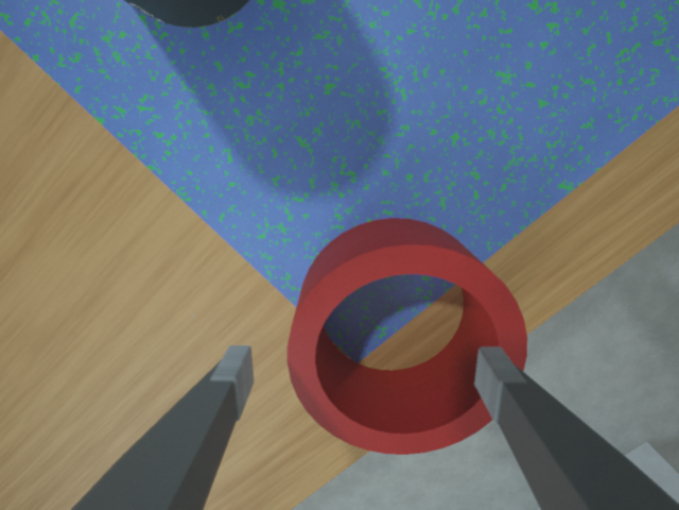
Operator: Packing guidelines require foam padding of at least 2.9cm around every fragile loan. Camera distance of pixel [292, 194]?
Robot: About 18.5cm
